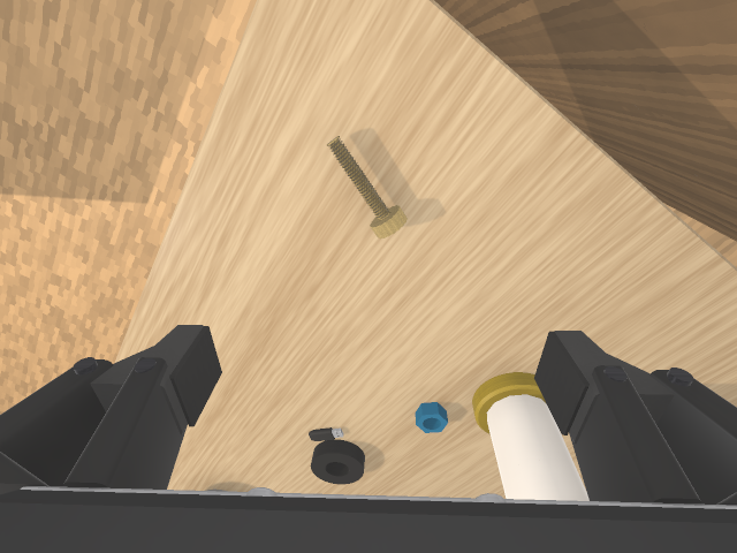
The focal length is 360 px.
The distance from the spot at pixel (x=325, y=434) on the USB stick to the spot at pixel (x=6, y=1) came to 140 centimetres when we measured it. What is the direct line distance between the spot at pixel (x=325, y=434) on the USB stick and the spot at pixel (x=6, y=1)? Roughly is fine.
140 centimetres
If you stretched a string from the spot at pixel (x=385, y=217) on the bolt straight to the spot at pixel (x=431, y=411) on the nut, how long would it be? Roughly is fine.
24 centimetres
